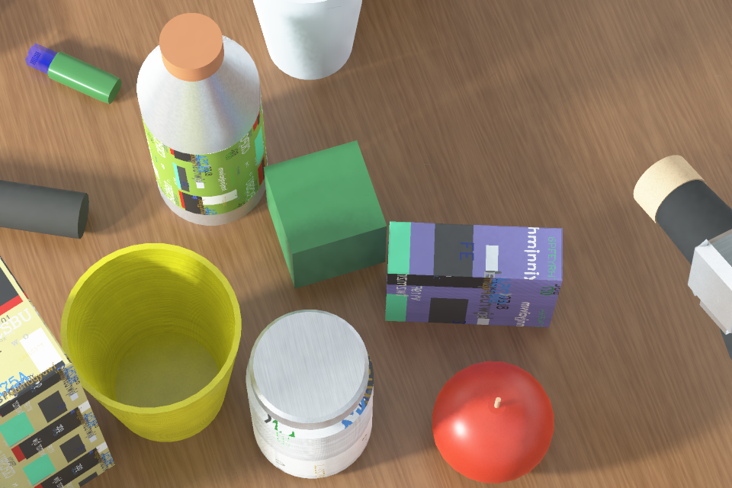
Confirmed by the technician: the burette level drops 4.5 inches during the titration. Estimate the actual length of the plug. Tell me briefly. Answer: It comes to about 2.2 inches.
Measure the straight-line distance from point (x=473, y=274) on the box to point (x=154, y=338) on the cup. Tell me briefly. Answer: 7 inches
